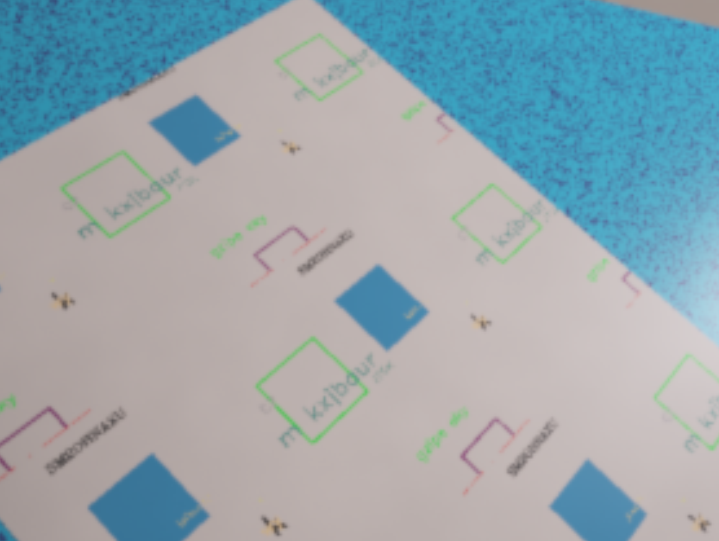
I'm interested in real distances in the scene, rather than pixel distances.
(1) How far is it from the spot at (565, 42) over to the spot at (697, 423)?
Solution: approx. 18 centimeters
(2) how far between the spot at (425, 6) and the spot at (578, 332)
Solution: approx. 16.4 centimeters
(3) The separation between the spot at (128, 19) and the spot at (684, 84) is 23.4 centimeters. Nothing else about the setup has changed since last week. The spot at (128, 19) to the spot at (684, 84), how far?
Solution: 23.4 centimeters
